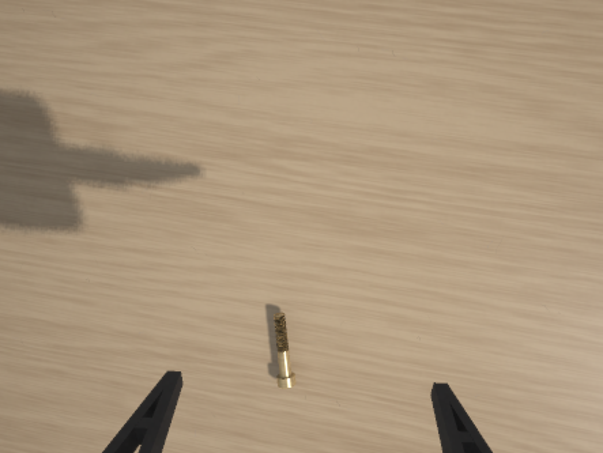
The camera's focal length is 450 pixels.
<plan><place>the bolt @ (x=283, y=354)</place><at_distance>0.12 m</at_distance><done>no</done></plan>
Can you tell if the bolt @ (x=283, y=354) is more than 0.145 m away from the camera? Yes.
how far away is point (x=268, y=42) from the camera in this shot About 0.221 m.
